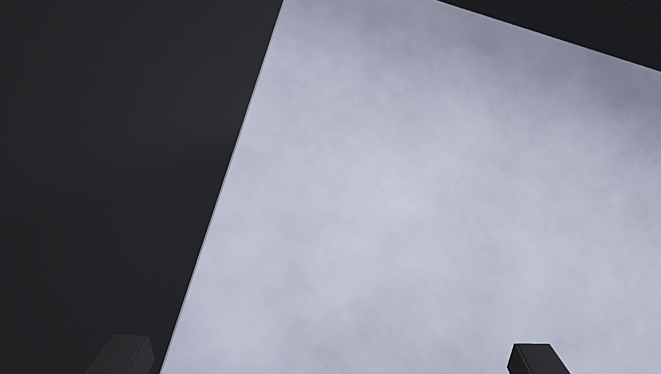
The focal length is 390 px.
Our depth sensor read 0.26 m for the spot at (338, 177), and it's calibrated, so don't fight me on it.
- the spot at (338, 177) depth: 0.26 m
